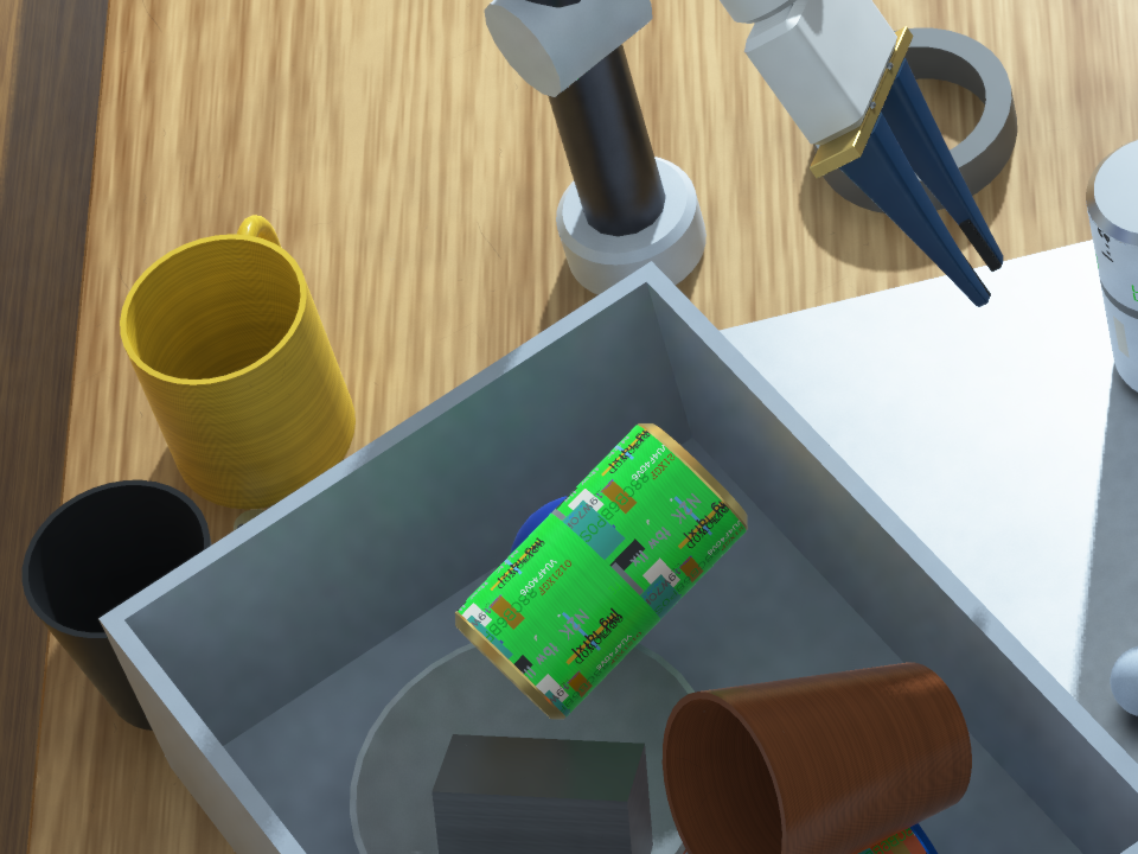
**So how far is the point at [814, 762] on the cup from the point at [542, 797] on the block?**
15 centimeters

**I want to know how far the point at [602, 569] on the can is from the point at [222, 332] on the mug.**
36 centimeters

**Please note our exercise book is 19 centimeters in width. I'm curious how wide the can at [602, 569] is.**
7 centimeters

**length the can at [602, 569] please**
12 centimeters

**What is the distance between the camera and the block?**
195 centimeters

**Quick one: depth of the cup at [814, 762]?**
185 centimeters

